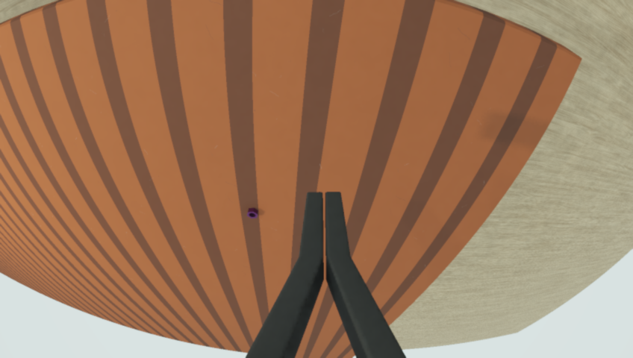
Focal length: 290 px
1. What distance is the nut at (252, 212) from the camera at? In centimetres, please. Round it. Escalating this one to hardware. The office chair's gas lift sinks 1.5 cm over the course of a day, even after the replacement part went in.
27
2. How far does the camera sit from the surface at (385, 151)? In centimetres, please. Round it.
22
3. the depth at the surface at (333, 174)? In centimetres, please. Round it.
24
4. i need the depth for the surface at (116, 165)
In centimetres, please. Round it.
23
